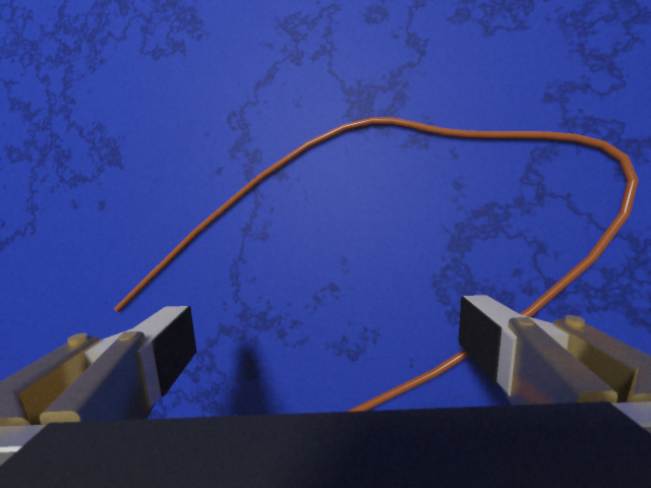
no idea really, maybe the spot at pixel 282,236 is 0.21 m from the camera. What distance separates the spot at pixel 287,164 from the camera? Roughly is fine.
0.16 m
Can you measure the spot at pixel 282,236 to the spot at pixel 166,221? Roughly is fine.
0.07 m
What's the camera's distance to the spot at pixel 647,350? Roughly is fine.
0.12 m
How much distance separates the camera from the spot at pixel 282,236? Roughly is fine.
0.16 m
